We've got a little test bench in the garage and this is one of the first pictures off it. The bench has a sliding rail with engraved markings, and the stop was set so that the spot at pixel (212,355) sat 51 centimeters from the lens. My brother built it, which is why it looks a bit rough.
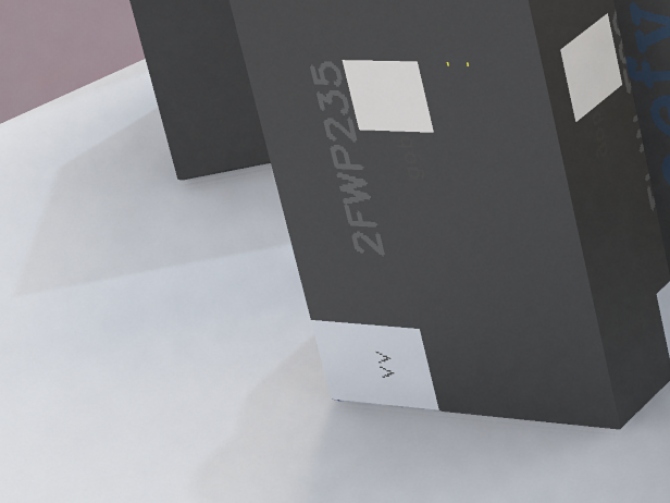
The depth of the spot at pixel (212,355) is 51 centimeters.
